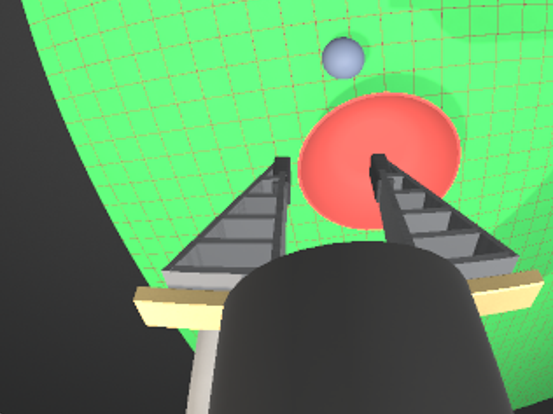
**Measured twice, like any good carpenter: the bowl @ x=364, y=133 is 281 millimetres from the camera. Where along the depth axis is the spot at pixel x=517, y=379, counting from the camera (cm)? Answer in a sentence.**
The depth is 60.2 centimeters.

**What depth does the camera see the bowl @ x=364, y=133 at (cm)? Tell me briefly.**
28.1 centimeters from the camera.

